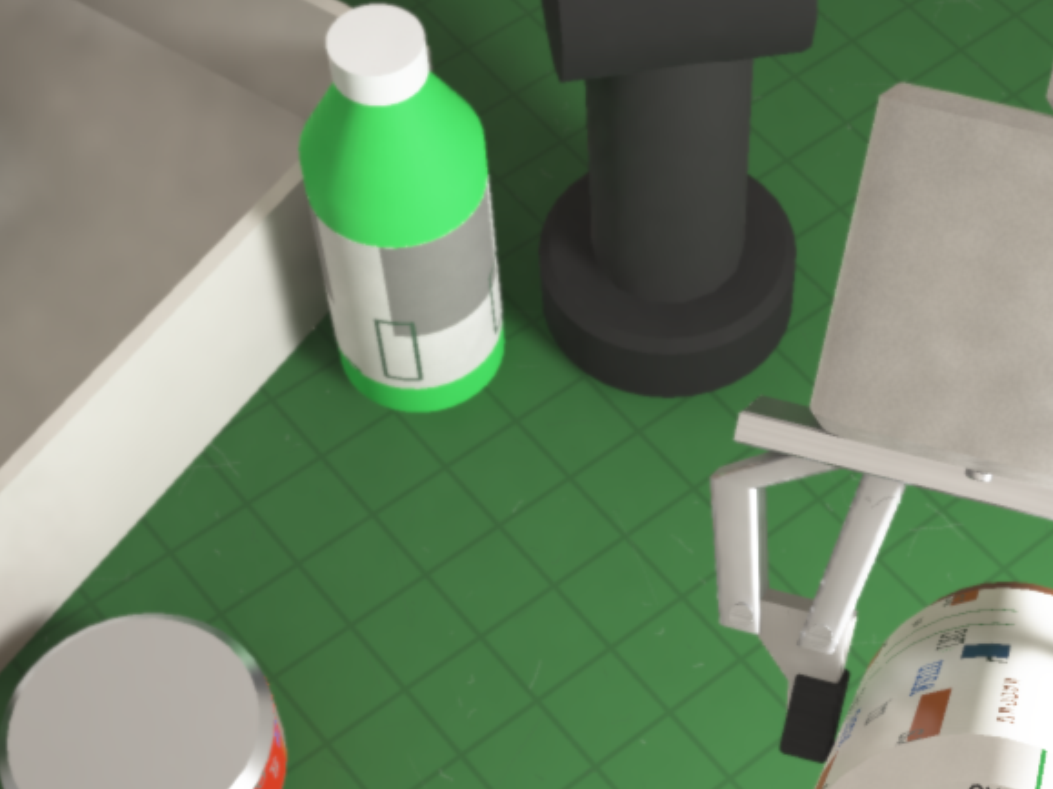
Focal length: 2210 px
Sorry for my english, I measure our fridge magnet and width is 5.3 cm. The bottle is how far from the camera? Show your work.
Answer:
Actual size ~ 5.7 cm
Opposite edges: (312, 219), (489, 196)
Apparent size = sqrt((489 - 312)**2 + (219 - 196)**2) = 178 px
Distance = focal length * actual size / apparent size = 2210 * 5.7 / 178 = 70.8 cm
